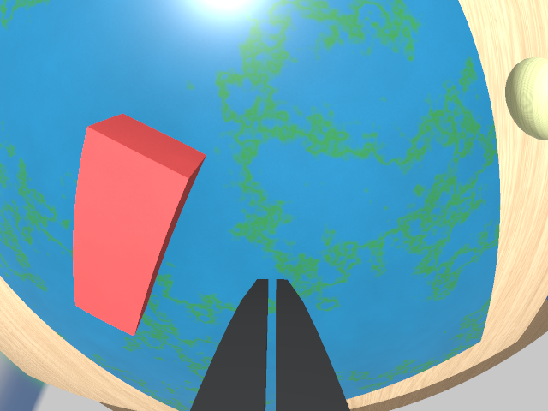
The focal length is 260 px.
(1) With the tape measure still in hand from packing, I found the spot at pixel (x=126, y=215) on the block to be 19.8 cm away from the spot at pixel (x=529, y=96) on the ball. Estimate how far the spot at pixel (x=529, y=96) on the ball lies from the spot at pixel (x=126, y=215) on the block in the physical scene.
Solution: 19.8 cm
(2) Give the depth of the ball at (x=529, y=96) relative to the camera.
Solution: About 7.1 cm
